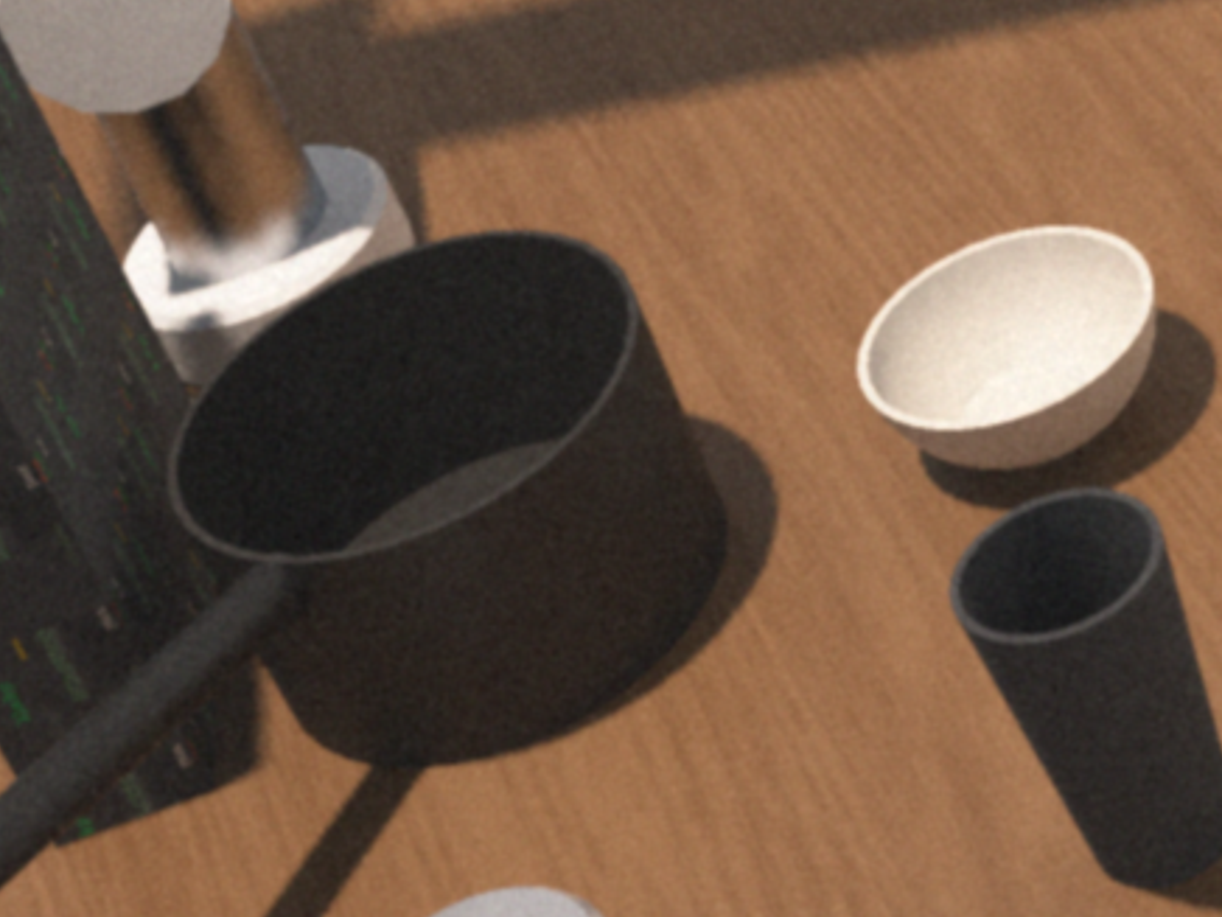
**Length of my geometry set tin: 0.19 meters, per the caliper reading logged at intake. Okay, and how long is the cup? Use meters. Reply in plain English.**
It measures roughly 0.12 meters.

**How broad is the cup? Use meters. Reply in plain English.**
0.06 meters wide.

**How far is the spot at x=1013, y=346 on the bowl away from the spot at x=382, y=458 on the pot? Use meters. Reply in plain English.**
I get 0.23 meters.

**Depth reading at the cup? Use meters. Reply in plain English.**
Approximately 1.36 meters.

